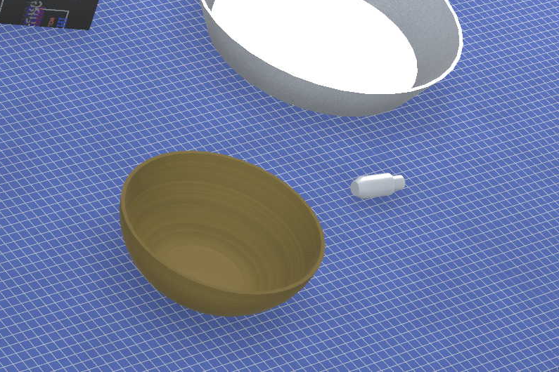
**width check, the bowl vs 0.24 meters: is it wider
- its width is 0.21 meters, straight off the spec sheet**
no

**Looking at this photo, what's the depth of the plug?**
2.93 meters

